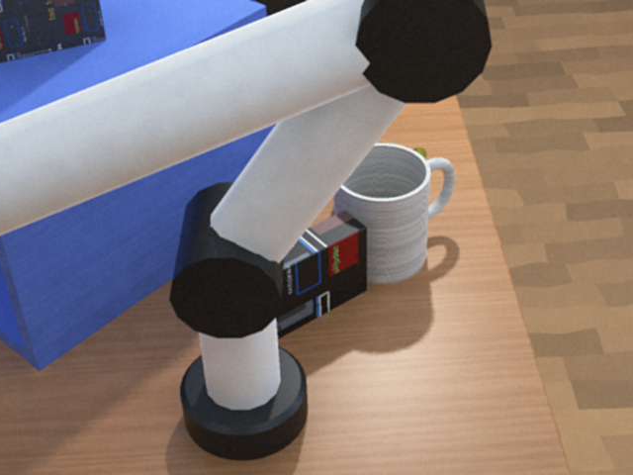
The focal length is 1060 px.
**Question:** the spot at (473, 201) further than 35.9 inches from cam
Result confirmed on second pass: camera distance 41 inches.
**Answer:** yes

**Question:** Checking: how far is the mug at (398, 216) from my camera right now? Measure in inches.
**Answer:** 35.7 inches

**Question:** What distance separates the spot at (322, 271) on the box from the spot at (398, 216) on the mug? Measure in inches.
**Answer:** 3.2 inches

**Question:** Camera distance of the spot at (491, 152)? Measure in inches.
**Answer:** 92.9 inches

